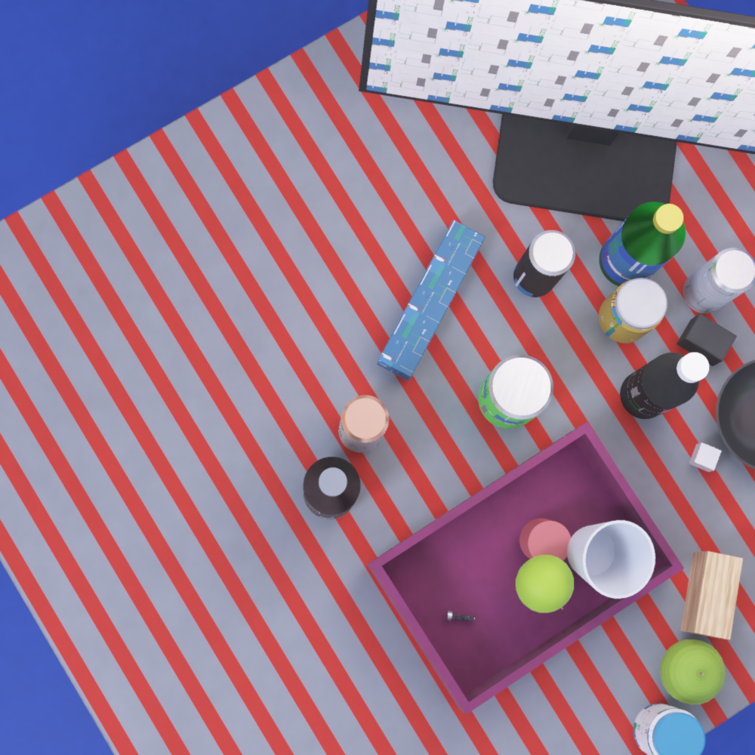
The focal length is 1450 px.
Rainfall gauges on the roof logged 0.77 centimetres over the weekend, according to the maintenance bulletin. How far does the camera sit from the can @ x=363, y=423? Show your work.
True span ≈ 5.2 cm
Edge pixels: (342, 413), (383, 434)
Apparent span = √((383 - 342)² + (434 - 413)²) = 46 px
Depth = focal length × true span / apparent span = 1450 × 5.2 / 46 = 163.9 cm
